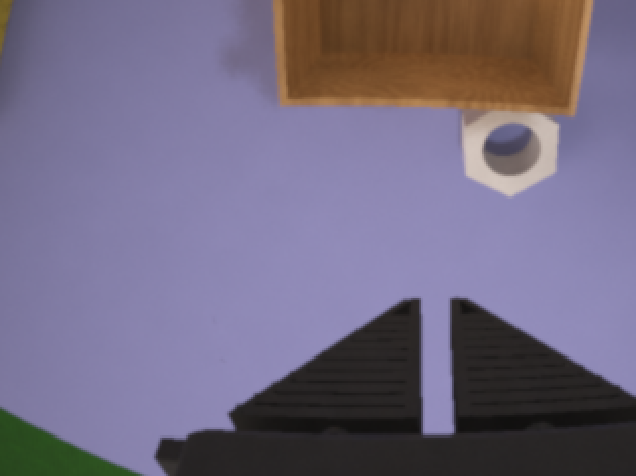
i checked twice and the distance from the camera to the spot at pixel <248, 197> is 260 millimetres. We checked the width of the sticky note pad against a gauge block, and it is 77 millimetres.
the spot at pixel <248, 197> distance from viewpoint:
260 millimetres.
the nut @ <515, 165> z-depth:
215 millimetres.
